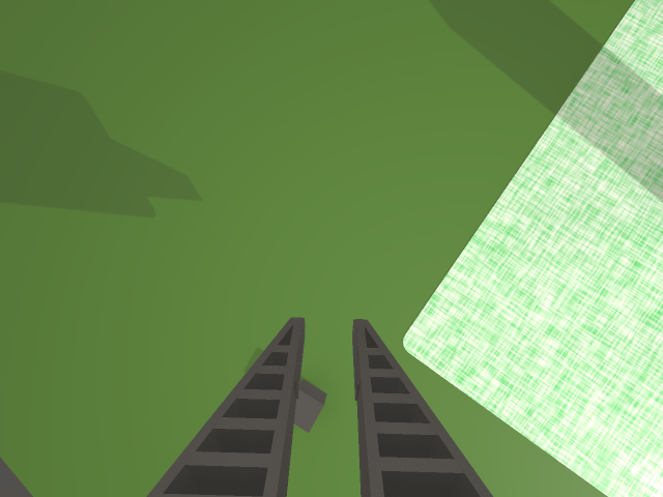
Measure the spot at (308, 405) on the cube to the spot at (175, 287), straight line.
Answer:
120 mm
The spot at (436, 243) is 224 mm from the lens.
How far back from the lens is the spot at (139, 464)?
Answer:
224 mm
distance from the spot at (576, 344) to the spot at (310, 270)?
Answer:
186 mm
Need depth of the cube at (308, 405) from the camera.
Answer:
200 mm
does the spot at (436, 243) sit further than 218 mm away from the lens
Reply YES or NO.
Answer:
YES
